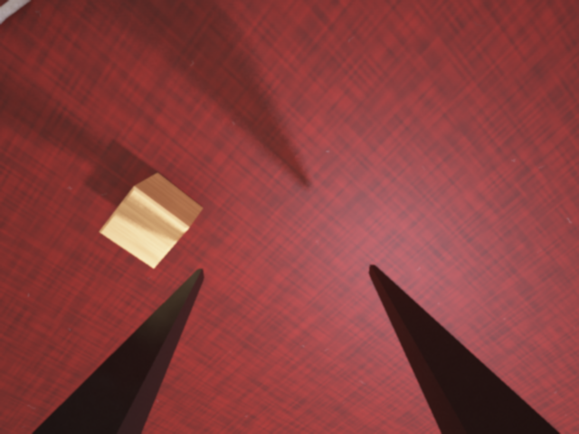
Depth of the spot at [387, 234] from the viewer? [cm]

Close to 17 cm.

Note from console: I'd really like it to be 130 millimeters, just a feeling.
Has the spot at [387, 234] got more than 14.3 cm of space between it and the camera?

Yes.

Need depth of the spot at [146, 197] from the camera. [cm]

I'd say 12.7 cm.

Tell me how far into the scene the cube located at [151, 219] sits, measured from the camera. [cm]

I'd estimate 13.1 cm.

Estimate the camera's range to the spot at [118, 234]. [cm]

Somewhere near 13.3 cm.

